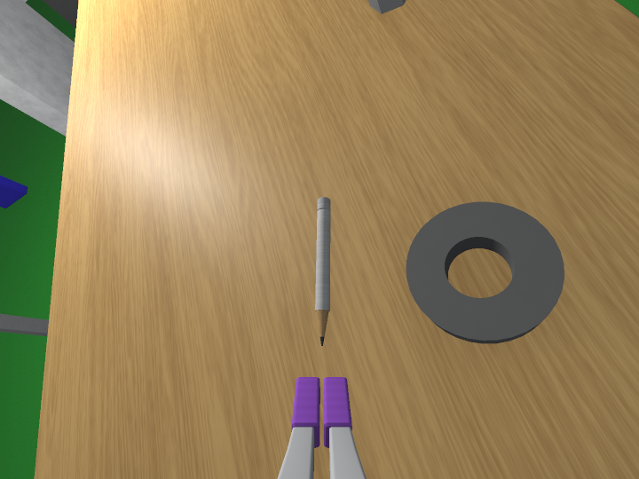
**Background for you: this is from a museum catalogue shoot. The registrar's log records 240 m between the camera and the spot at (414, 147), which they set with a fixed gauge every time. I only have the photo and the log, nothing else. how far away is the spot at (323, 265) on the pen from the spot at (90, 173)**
About 340 mm.

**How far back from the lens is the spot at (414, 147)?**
It looks closer to 235 mm, so I'd double-check that 240 m.

